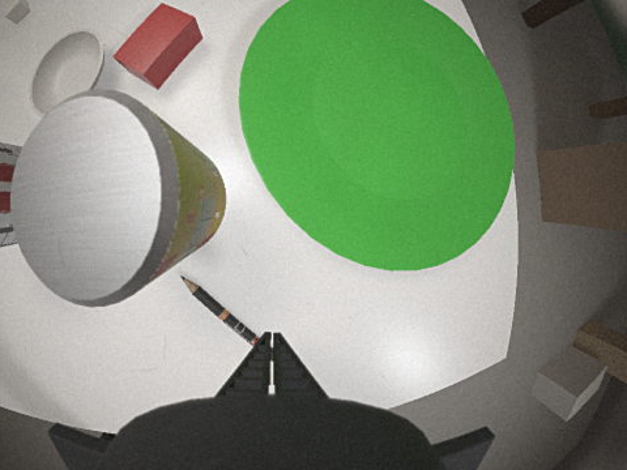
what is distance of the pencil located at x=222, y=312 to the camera 174 mm
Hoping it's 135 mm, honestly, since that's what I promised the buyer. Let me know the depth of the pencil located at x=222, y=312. 174 mm
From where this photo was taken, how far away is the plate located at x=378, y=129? 183 mm
